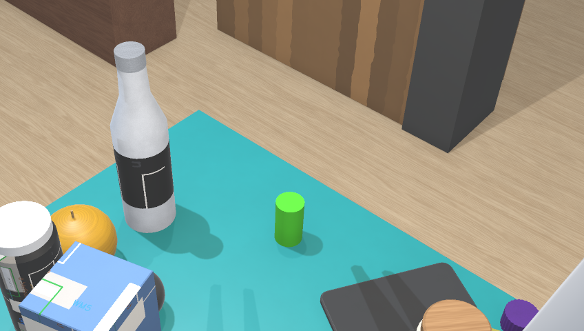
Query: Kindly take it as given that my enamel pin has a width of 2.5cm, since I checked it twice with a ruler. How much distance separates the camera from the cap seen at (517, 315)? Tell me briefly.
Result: Looks like 76.8cm.
